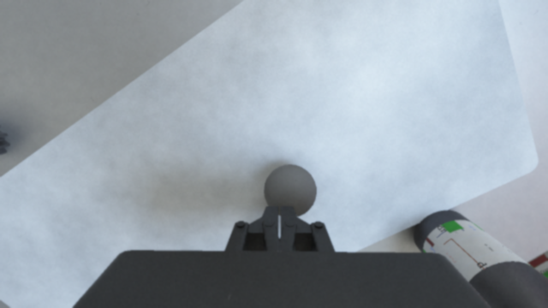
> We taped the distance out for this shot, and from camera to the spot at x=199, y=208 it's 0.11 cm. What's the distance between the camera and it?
That 0.11 cm doesn't fit this picture. I'd estimate 20.1 cm.
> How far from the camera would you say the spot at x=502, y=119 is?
17.5 cm
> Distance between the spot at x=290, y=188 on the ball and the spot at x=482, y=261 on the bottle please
13.5 cm
